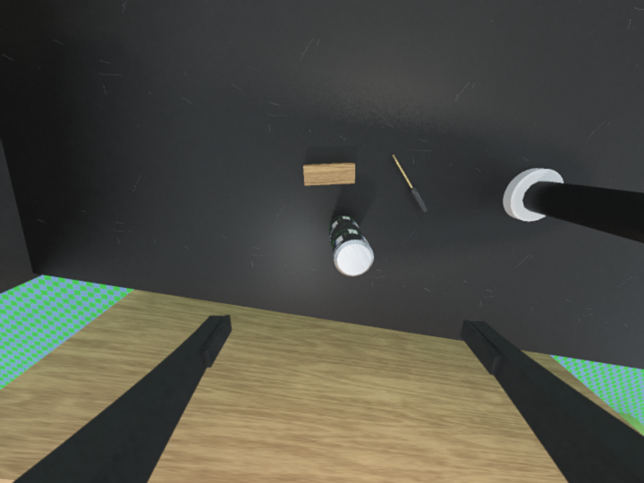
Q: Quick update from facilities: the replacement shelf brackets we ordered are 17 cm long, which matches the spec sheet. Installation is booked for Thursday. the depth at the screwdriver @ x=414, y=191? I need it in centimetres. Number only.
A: 40
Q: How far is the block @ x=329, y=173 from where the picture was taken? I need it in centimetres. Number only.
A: 35.4
